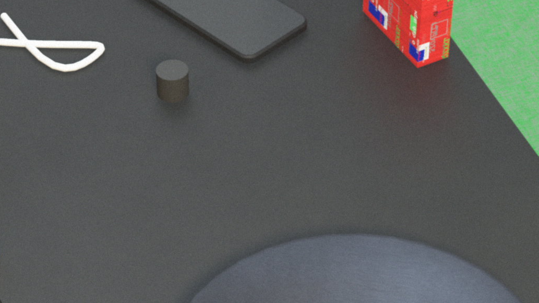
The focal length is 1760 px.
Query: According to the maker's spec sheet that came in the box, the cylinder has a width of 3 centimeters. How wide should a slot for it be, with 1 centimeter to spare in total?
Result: 4 centimeters
